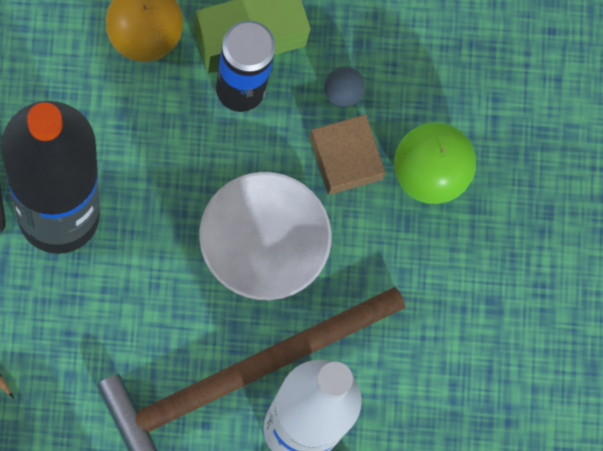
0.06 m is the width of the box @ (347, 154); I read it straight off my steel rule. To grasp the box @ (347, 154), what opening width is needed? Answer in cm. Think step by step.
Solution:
Real size ~ 6.0 cm (given)
Answer: 6.0 cm
